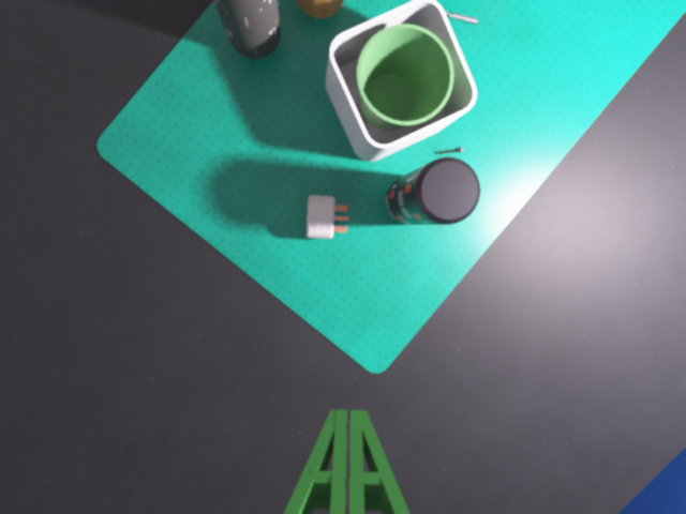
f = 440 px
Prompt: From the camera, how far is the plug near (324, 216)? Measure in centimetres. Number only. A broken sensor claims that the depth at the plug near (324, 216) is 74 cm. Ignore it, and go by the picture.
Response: 43

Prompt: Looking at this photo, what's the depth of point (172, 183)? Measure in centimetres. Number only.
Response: 45

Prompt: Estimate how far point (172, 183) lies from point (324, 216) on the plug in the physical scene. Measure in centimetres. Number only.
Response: 16

